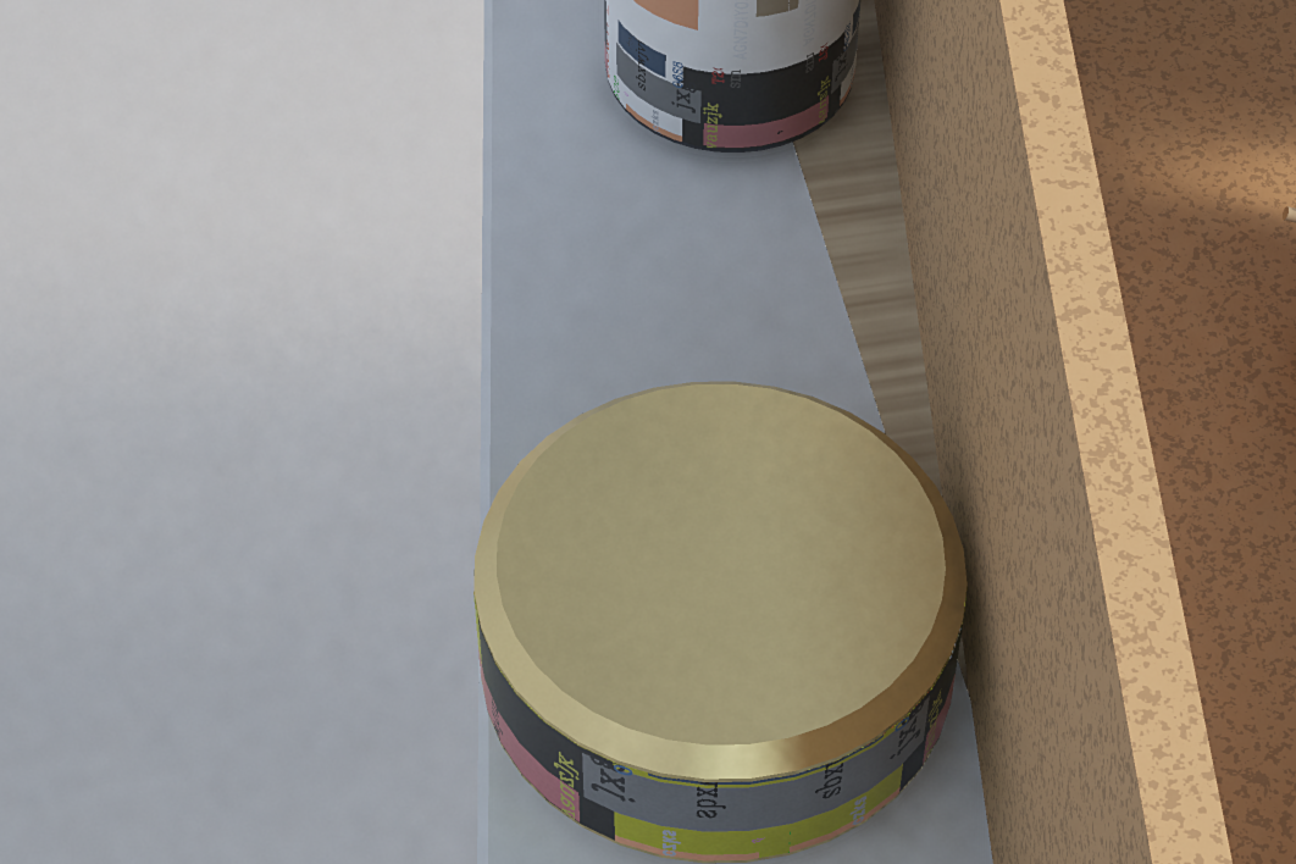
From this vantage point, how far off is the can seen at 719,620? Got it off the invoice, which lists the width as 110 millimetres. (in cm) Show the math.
Actual span: about 11.0 cm (from the question)
Edge pixels: (476, 622), (962, 622)
Span in the image = 962 - 476 = 486 px
Focal length: about 2850 px
Distance from the camera = focal length * actual span / span in the image = 2850 * 11.0 / 486 = 64.5 cm
